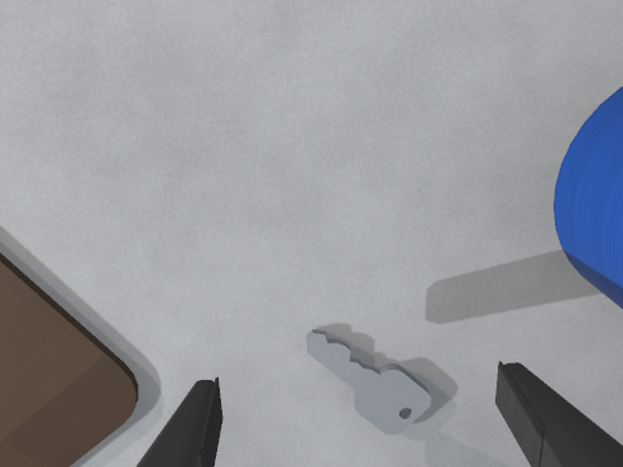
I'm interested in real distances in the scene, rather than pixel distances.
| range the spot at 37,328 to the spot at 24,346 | 0.7 cm |
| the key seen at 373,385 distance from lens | 15.7 cm |
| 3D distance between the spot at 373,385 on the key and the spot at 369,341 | 1.3 cm |
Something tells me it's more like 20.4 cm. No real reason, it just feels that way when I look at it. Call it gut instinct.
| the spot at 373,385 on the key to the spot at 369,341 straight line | 1.3 cm |
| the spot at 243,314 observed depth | 15.3 cm |
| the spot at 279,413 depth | 16.4 cm |
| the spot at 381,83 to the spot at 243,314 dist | 7.2 cm |
